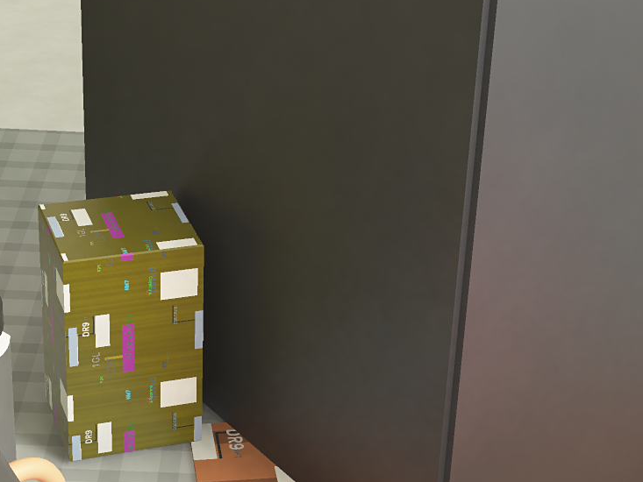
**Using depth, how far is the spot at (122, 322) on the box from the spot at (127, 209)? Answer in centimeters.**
About 6.2 centimetres, straight-line.

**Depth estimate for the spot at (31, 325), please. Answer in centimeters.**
Around 98.7 centimetres.

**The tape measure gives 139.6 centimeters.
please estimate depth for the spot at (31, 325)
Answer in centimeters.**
The camera is 139.6 centimetres from the spot at (31, 325).

